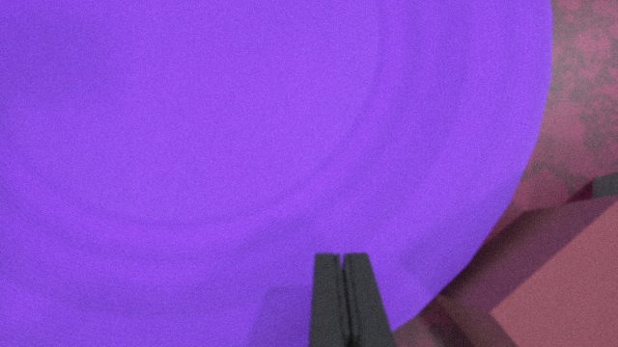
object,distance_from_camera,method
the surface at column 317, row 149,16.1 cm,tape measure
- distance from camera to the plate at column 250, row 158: 16 cm
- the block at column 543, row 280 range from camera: 10.5 cm
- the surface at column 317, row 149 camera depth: 16.1 cm
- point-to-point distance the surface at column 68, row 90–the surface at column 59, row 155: 2.9 cm
